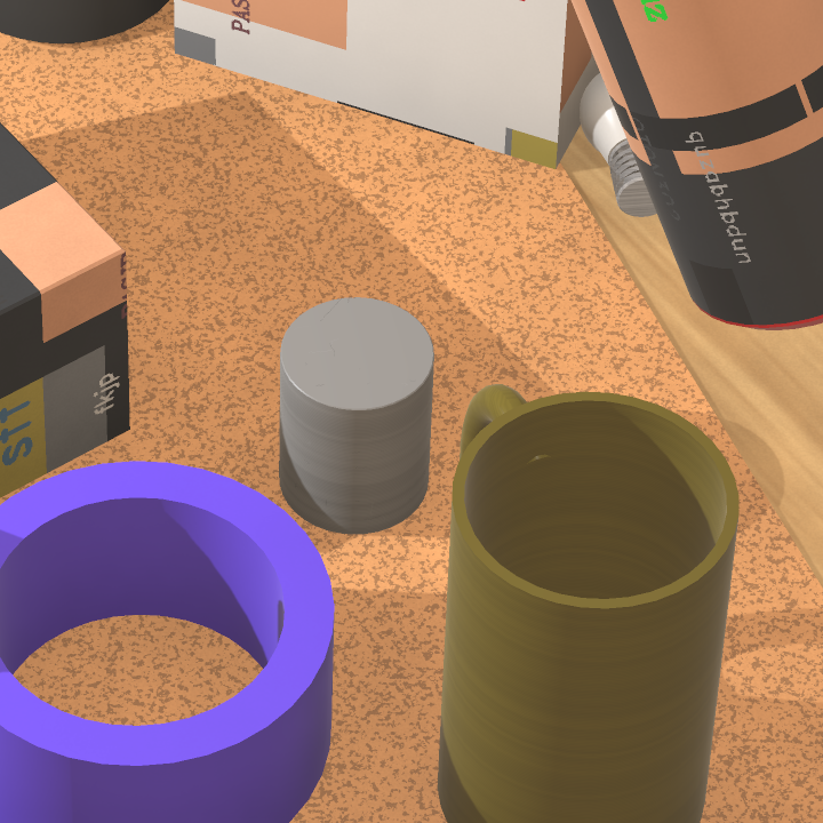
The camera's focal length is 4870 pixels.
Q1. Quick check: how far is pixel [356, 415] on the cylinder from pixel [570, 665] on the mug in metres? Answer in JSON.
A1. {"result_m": 0.137}

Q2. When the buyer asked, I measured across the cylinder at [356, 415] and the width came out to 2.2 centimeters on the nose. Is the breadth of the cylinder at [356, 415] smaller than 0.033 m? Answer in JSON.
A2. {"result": true}

